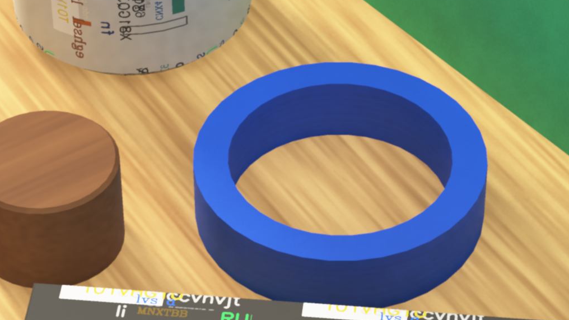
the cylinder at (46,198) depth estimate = 773 mm
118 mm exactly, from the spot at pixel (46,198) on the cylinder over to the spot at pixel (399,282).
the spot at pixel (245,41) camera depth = 888 mm
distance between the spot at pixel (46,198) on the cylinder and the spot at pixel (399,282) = 118 mm
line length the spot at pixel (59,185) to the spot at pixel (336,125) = 117 mm
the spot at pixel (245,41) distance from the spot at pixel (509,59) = 104 mm
